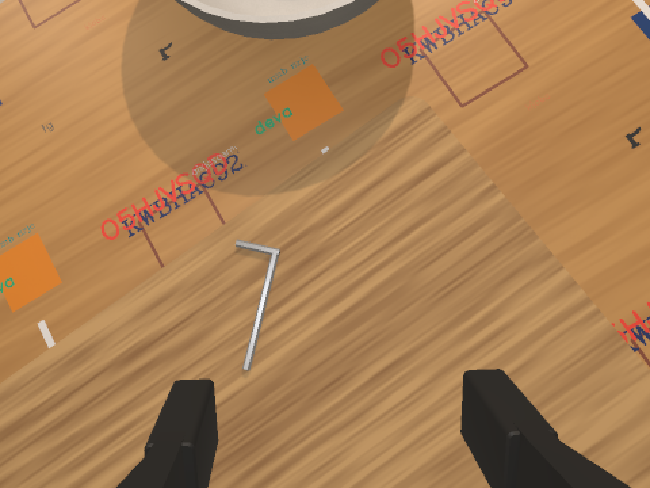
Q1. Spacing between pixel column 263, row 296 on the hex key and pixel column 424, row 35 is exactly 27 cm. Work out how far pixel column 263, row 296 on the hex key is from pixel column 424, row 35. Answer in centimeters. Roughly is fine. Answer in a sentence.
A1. Measured in 3D, the distance from pixel column 263, row 296 on the hex key to pixel column 424, row 35 is 27 cm.

